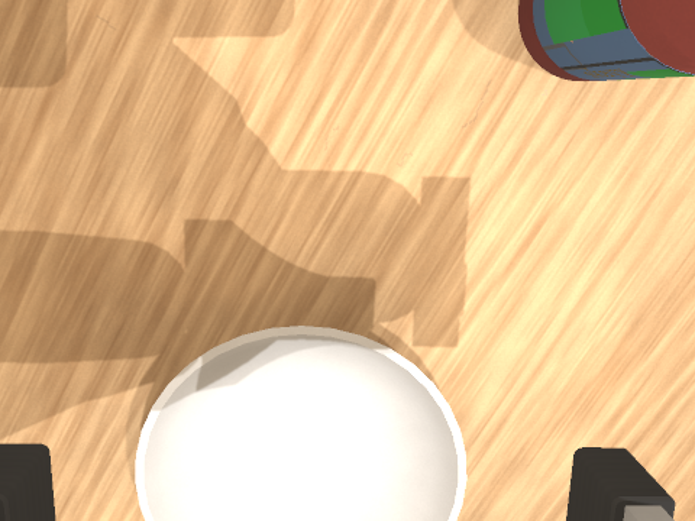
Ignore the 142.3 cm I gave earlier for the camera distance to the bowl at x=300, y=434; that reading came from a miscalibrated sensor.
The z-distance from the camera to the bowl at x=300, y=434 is 23.8 cm.
